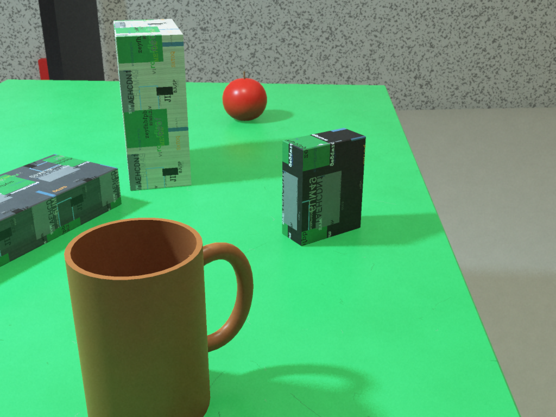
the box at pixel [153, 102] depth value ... 0.636 metres.
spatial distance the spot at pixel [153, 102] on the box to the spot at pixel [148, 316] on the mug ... 0.363 metres.
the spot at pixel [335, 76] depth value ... 3.327 metres.
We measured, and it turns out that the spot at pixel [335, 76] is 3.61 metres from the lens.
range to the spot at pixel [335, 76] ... 3.61 metres.
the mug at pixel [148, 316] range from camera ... 0.34 metres.
